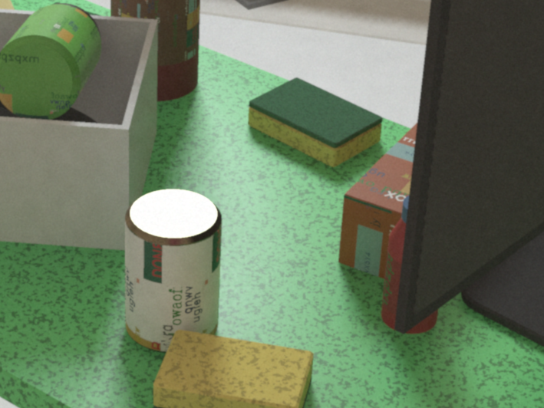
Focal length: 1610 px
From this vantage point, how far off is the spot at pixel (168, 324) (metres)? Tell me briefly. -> Estimated at 1.24 m.
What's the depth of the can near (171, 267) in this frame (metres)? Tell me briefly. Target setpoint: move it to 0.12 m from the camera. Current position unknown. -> I'd say 1.21 m.
